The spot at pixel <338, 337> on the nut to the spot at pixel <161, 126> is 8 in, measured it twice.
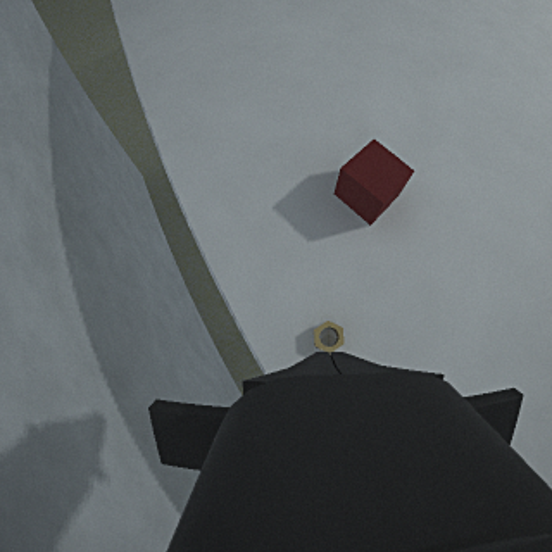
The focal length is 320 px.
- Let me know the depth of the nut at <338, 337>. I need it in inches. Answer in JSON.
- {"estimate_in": 6.9}
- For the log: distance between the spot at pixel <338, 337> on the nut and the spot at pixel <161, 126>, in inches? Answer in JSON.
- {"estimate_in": 8}
